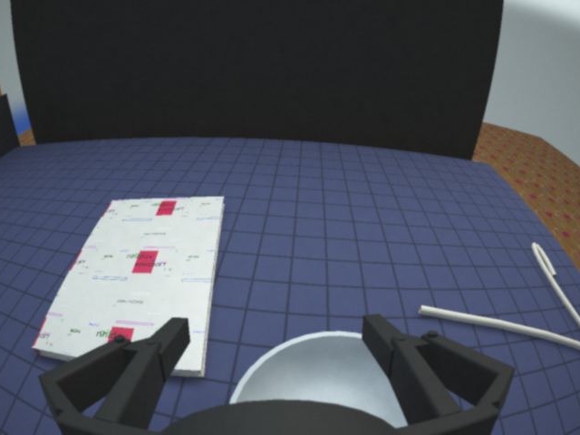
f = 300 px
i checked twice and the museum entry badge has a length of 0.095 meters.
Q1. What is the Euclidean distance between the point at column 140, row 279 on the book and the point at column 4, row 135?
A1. 0.652 meters

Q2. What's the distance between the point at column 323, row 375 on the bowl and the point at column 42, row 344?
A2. 0.2 meters

